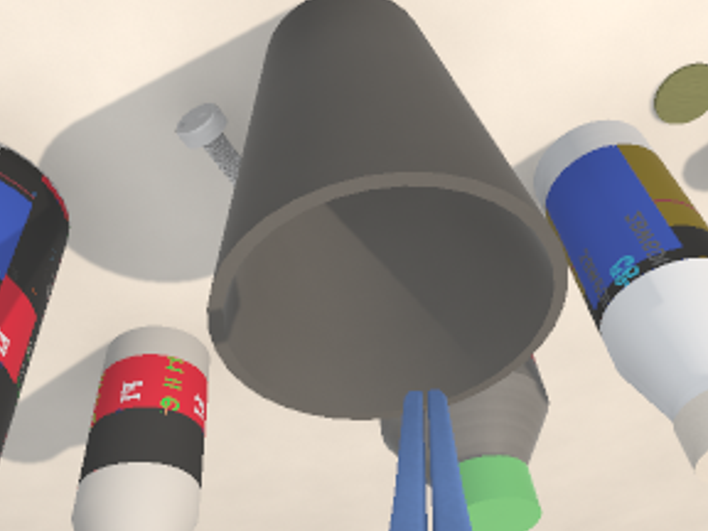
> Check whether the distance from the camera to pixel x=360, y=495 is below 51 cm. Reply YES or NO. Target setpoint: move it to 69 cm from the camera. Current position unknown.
YES.
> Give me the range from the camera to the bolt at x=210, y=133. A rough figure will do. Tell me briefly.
The bolt at x=210, y=133 sits about 21 cm away.
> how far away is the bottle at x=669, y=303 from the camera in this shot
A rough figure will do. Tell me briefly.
About 18 cm.
